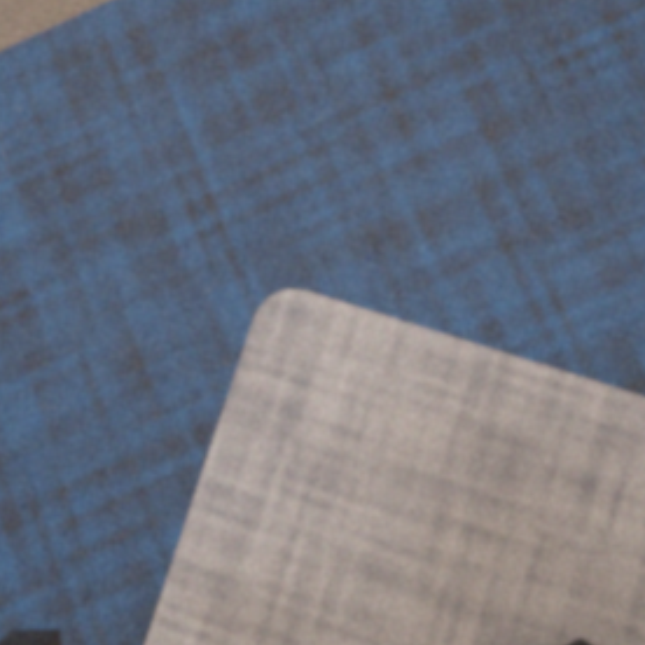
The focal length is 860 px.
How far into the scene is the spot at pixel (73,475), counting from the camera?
~0.226 m

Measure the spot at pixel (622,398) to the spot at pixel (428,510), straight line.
~0.053 m

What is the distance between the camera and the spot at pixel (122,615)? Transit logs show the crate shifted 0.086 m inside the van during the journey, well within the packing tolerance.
~0.222 m

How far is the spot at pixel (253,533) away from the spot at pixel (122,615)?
~0.038 m

